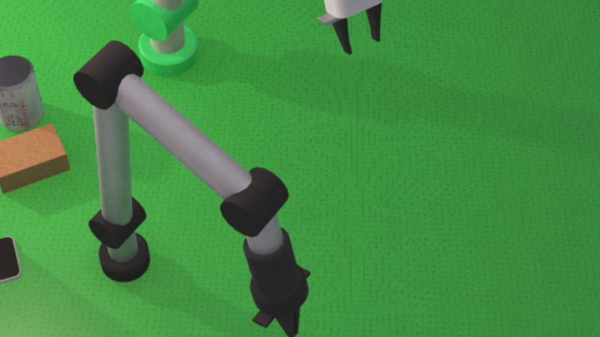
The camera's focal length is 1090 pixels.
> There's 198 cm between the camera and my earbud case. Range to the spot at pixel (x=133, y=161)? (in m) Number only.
1.73
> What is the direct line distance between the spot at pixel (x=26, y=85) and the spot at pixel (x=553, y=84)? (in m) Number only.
0.86
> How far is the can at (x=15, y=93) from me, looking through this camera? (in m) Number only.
1.68
